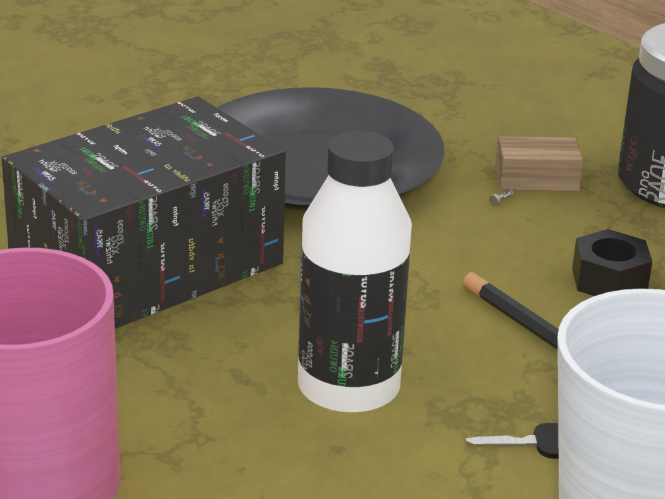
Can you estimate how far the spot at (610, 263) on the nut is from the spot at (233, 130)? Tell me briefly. roughly 8.5 inches
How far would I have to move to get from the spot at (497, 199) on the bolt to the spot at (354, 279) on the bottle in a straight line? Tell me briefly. About 9.2 inches apart.
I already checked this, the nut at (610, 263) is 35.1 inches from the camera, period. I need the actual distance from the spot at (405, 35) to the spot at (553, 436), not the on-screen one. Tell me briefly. Straight line: 18.6 inches.
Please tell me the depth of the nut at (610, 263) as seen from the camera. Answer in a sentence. You said it's 35.1 inches.
